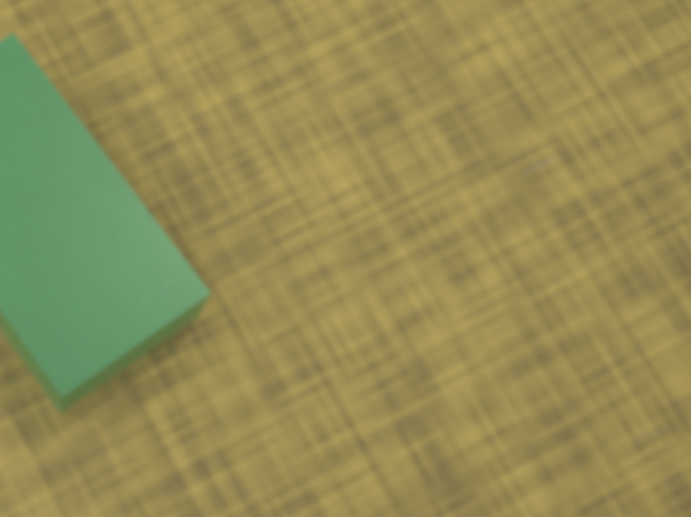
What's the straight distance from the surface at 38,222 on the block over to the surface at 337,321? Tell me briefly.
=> About 57 mm apart.
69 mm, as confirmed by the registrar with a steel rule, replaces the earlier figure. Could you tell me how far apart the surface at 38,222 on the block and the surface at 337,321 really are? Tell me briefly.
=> I get 69 mm.
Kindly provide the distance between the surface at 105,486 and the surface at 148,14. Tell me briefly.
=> It comes to 107 mm.
